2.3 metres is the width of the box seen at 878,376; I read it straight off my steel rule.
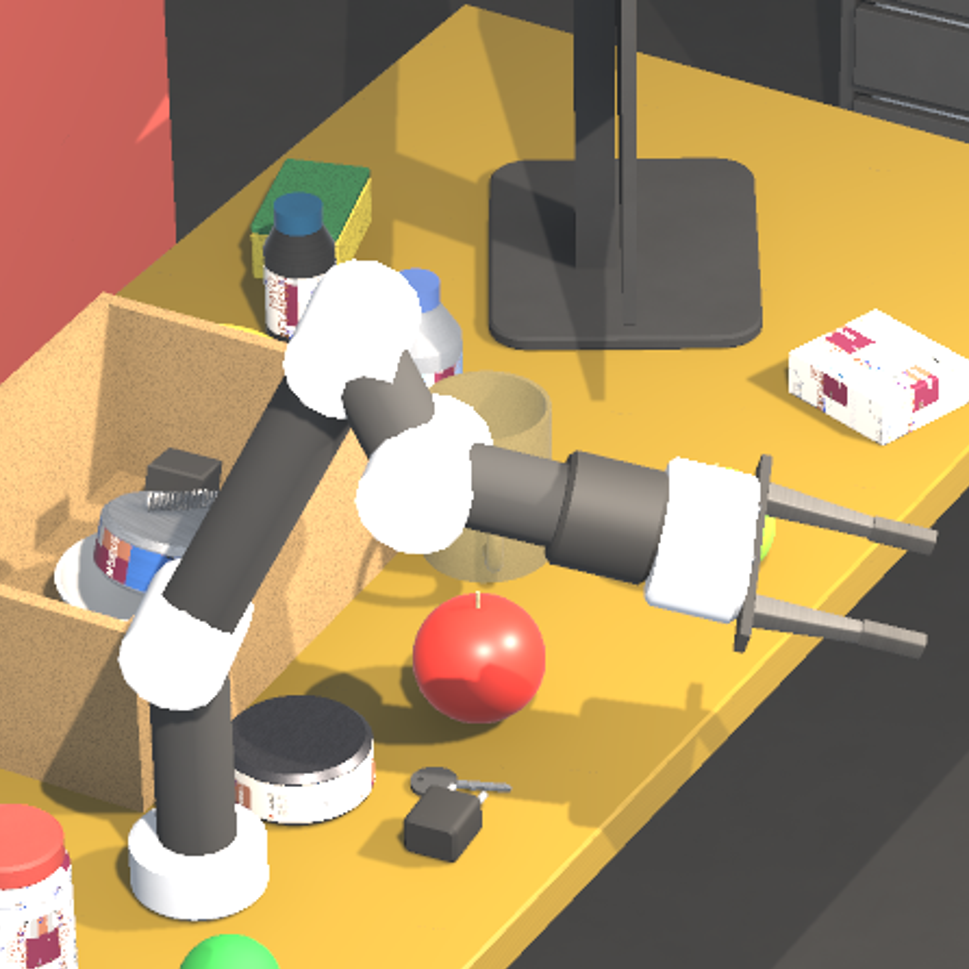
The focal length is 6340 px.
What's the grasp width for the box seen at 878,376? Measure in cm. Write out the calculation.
2.3 metres can't be right, so I'll go by the picture.
Depth ~ 384.8 cm
Opposite edges: (813, 341), (944, 413)
Span in pixels = sqrt((944 - 813)**2 + (413 - 341)**2) = 149 px
True span = depth * span in pixels / focal length = 384.8 * 149 / 6340 = 9.0 cm
